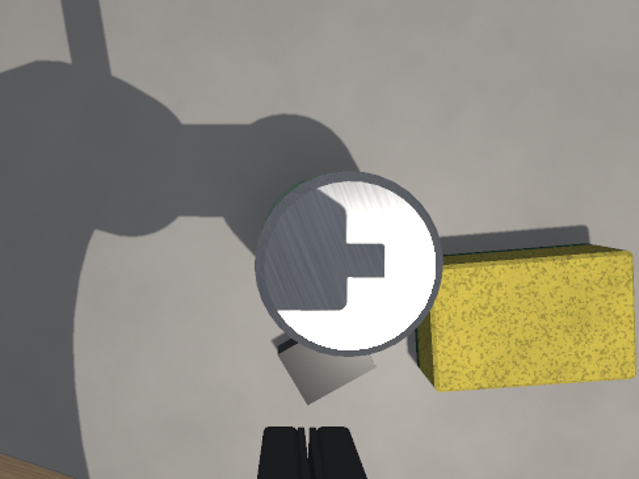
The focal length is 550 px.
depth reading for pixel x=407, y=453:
34 centimetres
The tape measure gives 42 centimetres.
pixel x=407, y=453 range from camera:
42 centimetres
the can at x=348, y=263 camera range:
27 centimetres
